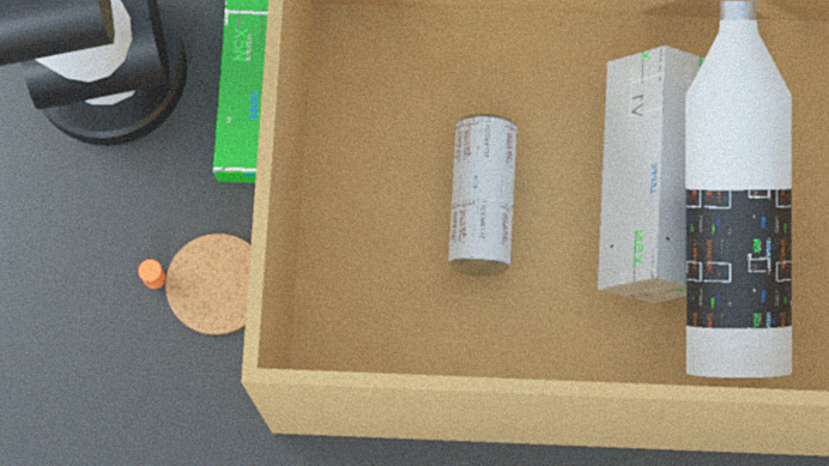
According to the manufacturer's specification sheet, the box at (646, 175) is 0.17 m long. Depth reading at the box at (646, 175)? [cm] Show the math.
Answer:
True span = 17.0 cm (your figure)
Endpoints: (637, 298), (657, 48)
Apparent span = √((657 − 637)² + (298 − 48)²) = 251 px
Focal length ≈ 3260 px
Depth = focal length × true span ÷ apparent span = 3260 × 17.0 ÷ 251 = 220.8 cm
